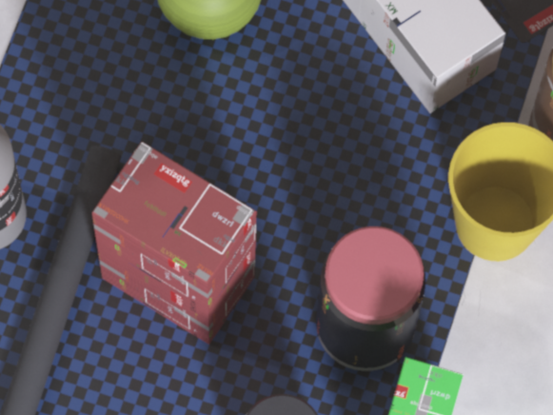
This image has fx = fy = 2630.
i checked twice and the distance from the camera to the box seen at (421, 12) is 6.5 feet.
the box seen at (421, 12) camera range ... 6.5 feet
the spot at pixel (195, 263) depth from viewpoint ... 6 feet
